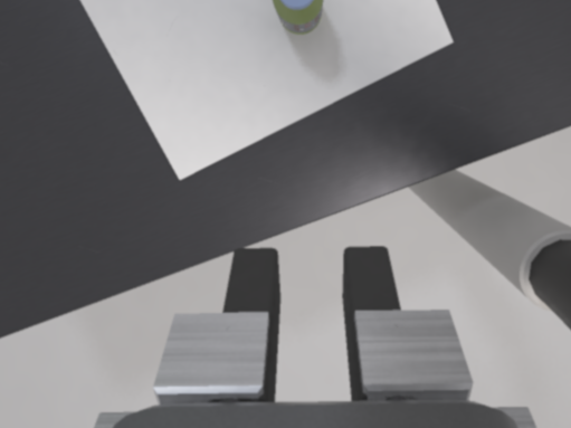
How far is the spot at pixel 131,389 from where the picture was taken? Approx. 160.7 cm.
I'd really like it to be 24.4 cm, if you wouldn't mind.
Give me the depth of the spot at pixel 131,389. Approx. 160.7 cm.
